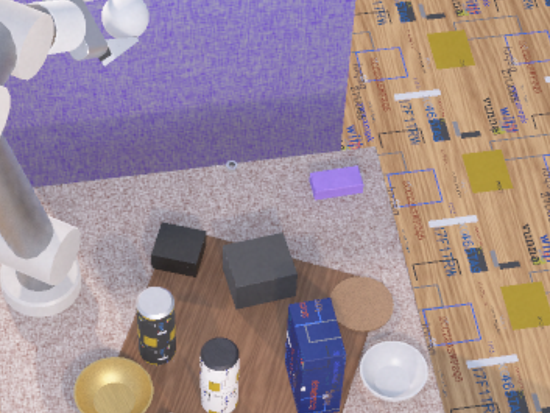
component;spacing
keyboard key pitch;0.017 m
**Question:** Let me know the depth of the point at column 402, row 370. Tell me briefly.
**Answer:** Measured from the camera, the point at column 402, row 370 is 2.53 m away.

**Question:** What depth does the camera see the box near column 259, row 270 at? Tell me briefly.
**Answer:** Measured from the camera, the box near column 259, row 270 is 2.55 m away.

